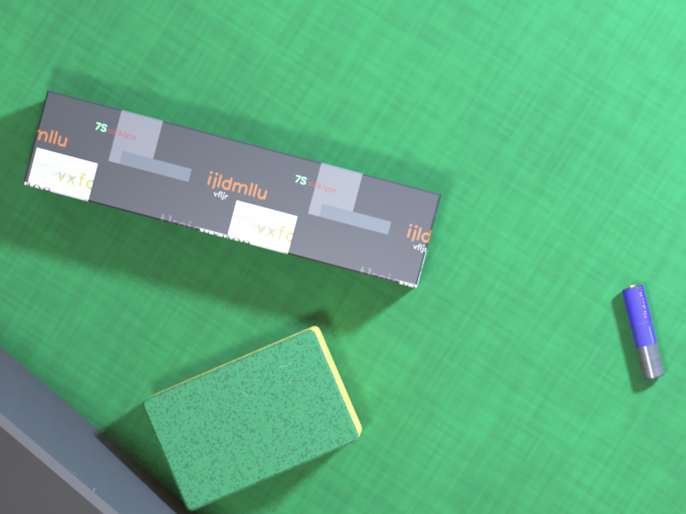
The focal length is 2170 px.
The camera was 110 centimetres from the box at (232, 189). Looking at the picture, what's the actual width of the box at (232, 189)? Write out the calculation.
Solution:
Distance from the camera = 110.0 cm, as given
Endpoints: (219, 236), (244, 142)
Apparent span = √((244 - 219)² + (236 - 142)²) = 97 px
True span = distance from the camera × apparent span / focal length = 110.0 × 97 / 2170 = 4.9 cm
